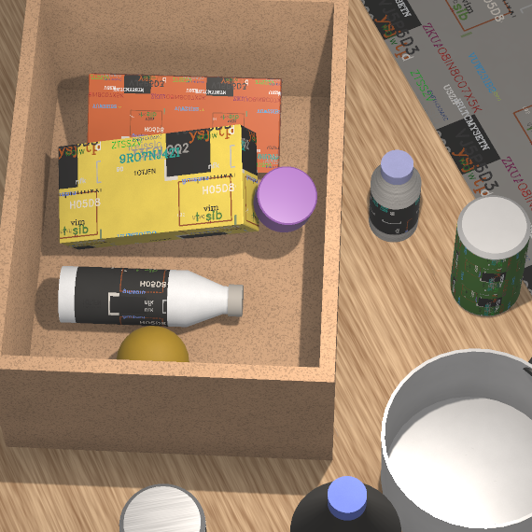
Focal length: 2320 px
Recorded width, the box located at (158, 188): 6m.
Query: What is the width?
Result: I think there's been a mix-up: it looks like 0.1m, not 6m.
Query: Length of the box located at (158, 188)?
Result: 0.19m
